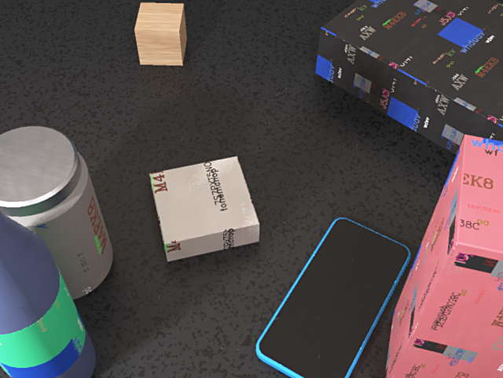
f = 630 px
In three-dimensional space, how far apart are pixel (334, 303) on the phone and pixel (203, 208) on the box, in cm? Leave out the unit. 13.2
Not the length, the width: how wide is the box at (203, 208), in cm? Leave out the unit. 7.9
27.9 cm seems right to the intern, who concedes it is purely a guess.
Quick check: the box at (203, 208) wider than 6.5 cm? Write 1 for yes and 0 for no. 1
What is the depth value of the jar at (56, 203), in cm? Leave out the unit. 41.8
